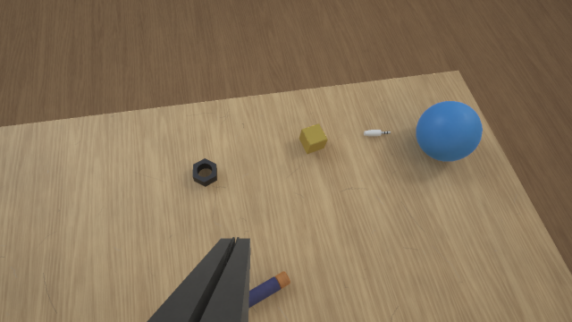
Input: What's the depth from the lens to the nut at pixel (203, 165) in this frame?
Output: ~39.7 cm
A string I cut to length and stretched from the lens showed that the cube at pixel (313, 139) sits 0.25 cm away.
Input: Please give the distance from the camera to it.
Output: Roughly 41 cm. The 0.25 cm figure must have the wrong number or unit.
